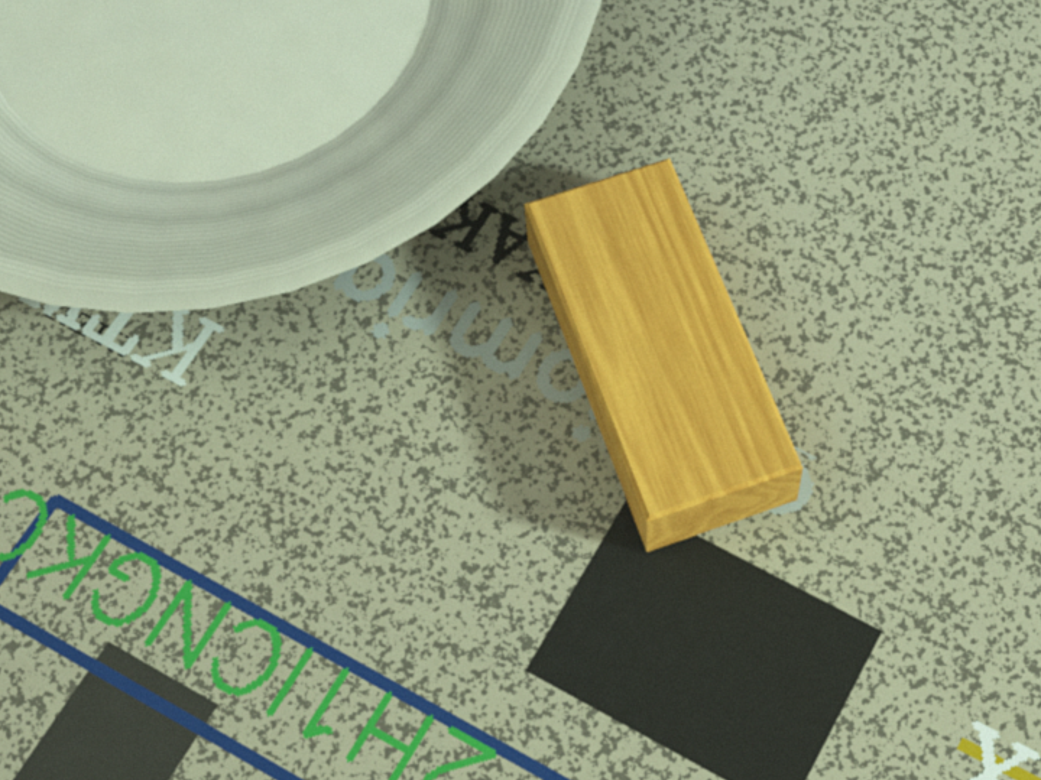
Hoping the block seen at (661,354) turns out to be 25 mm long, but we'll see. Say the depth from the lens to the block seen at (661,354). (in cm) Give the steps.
True size ≈ 6.0 cm
Opposite edges: (597, 180), (729, 521)
Apparent size = √((729 - 597)² + (521 - 180)²) = 366 px
Focal length ≈ 2000 px
Depth = focal length · true size / apparent size = 2000 · 6.0 / 366 = 32.8 cm
